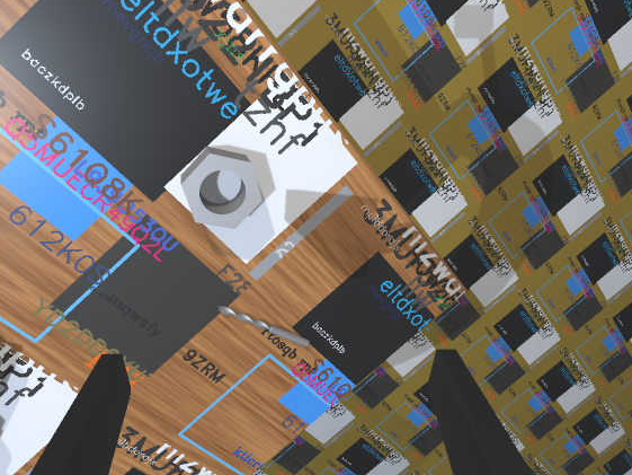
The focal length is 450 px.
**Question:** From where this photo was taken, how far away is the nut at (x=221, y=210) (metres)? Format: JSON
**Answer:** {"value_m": 0.25}

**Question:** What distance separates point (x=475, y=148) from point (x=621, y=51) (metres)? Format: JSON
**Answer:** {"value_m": 0.396}

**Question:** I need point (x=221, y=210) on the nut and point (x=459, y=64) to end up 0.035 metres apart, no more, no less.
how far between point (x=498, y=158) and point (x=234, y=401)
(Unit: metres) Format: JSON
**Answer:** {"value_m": 0.948}

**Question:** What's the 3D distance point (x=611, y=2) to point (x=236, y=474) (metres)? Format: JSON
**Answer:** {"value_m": 1.188}

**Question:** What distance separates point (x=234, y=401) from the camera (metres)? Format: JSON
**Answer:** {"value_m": 0.317}

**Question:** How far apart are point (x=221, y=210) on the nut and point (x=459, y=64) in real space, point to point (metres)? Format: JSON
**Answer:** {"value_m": 0.869}

